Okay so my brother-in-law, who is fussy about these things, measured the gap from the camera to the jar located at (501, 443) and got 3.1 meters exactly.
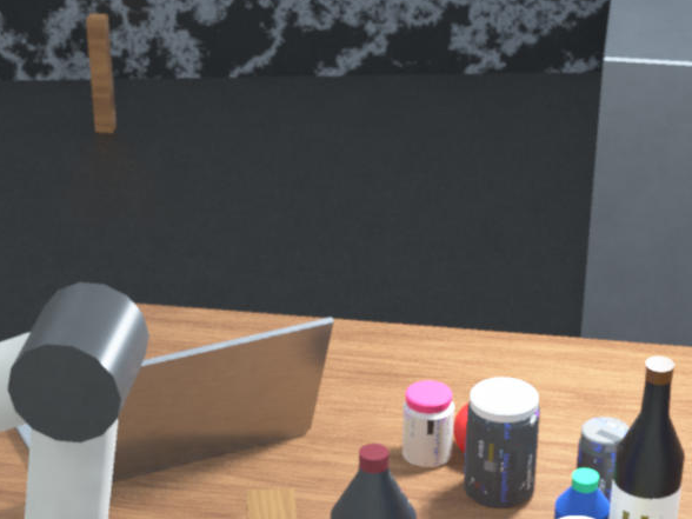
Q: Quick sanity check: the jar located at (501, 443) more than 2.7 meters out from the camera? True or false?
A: True
